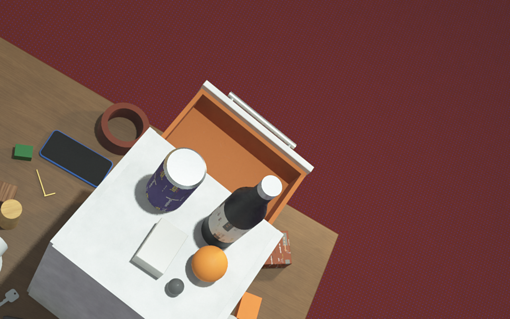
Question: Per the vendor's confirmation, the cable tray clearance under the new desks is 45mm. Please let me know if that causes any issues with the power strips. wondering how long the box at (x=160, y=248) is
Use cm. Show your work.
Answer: Depth ≈ 116.8 cm
Edge pixels: (145, 269), (175, 226)
Span in the image = √((175 − 145)² + (269 − 226)²) = 52 px
Focal length ≈ 760 px
True span = depth × span in the image / focal length = 116.8 × 52 / 760 = 8.0 cm
